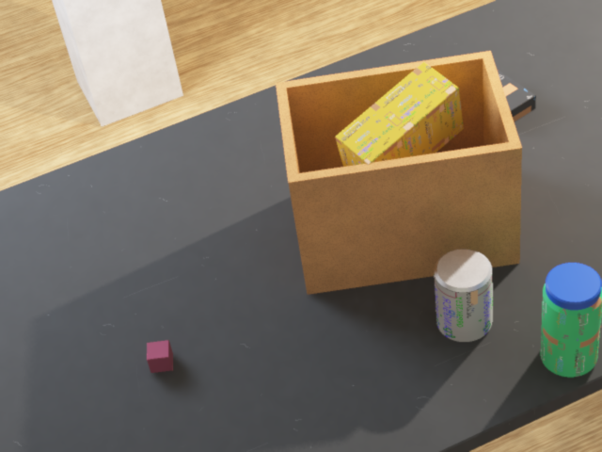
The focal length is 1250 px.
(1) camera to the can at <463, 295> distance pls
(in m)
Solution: 1.59
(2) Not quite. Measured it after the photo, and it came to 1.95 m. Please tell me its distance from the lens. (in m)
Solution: 1.95
